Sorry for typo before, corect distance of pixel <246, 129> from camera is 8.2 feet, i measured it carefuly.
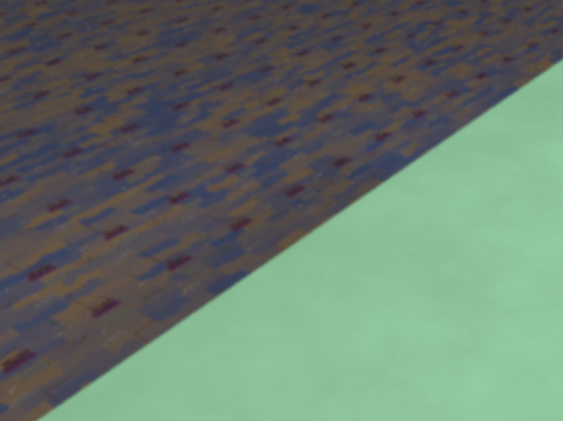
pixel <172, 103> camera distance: 8.8 feet
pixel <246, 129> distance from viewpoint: 8.2 feet
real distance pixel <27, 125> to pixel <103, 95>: 1 foot
